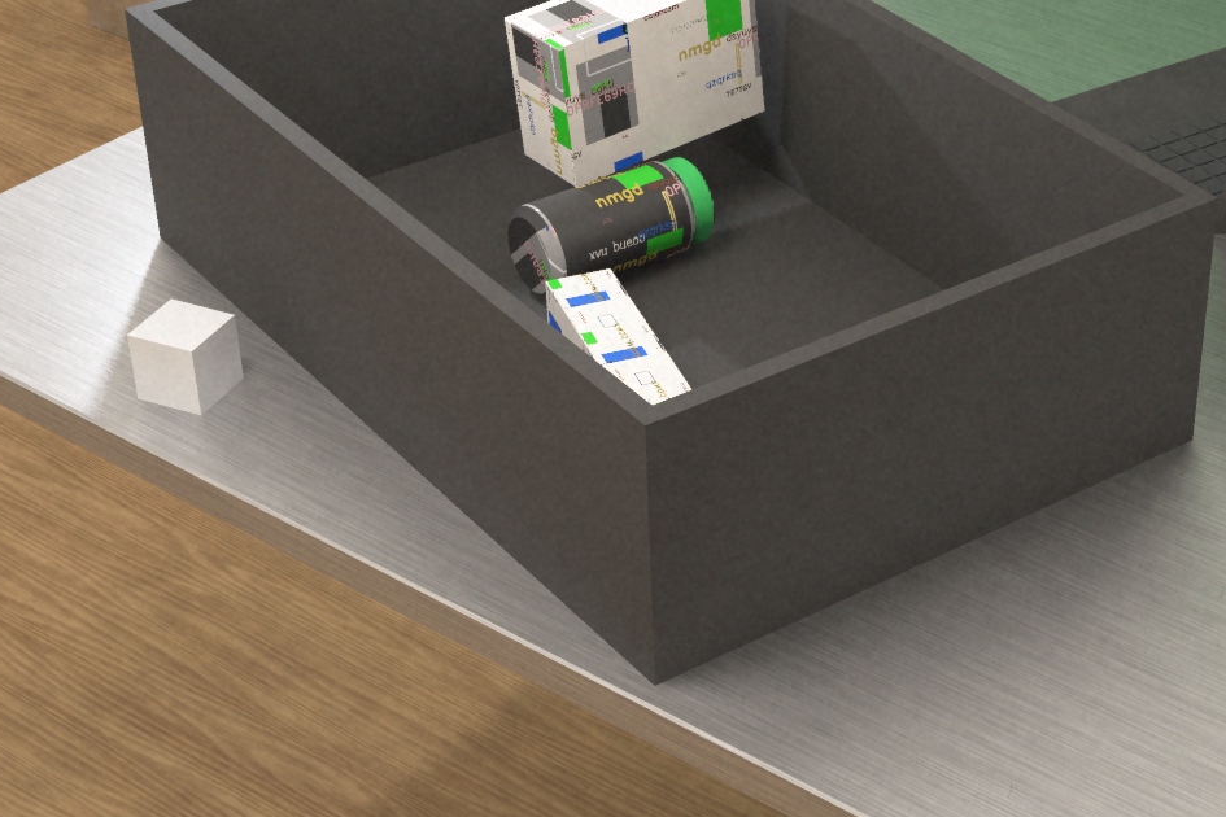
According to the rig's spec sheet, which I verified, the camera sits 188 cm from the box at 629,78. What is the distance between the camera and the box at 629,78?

Depth: 188 cm.

